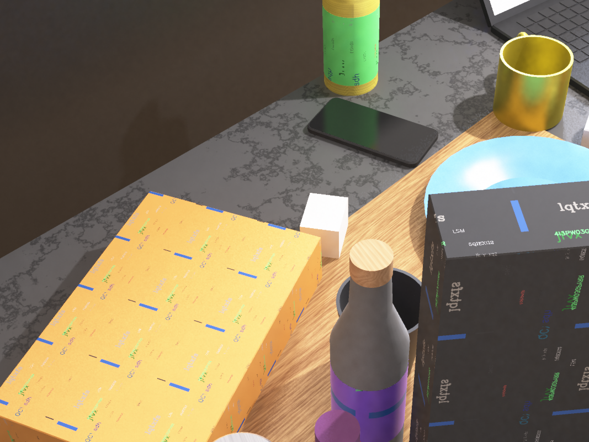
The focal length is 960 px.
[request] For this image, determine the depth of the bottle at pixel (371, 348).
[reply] 0.693m.
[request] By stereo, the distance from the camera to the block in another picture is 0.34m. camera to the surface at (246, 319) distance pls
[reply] 0.846m.
